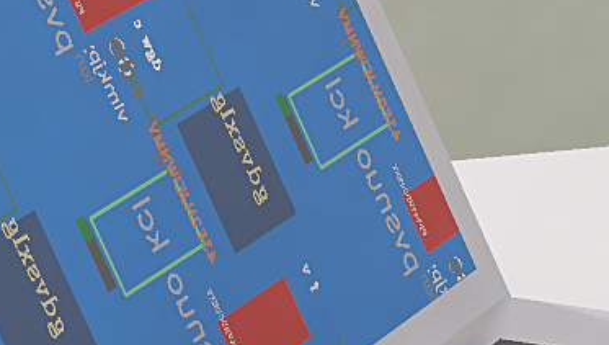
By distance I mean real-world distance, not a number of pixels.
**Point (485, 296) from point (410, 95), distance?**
4.9 centimetres

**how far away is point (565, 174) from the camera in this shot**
112.6 centimetres

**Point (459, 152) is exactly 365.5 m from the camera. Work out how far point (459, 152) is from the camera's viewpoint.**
That 365.5 m doesn't fit this picture. I'd estimate 365.5 centimetres.

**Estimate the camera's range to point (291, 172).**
96.5 centimetres

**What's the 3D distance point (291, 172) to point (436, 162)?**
5.6 centimetres

